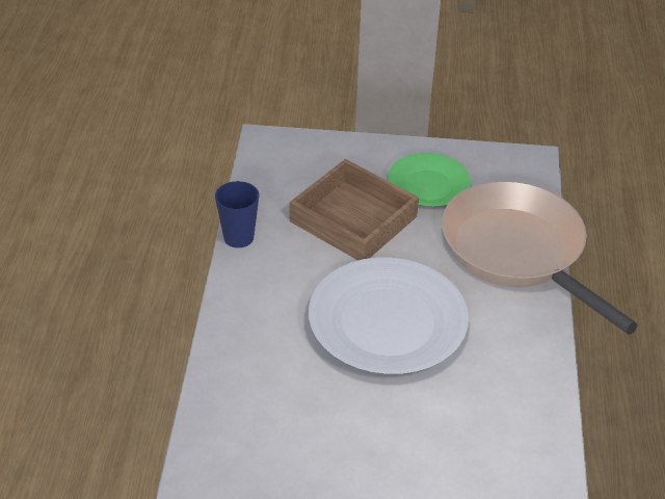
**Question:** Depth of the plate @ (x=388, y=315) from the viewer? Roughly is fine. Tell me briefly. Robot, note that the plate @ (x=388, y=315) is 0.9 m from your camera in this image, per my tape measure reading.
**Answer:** 0.9 m from the camera.

